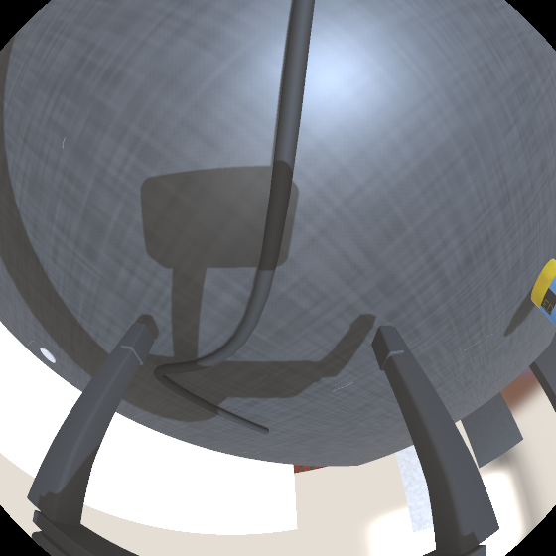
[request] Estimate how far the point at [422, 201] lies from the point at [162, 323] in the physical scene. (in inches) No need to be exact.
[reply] 5
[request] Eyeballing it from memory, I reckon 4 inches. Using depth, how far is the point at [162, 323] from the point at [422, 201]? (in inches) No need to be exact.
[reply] 5
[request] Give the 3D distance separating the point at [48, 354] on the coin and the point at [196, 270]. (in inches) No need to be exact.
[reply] 9
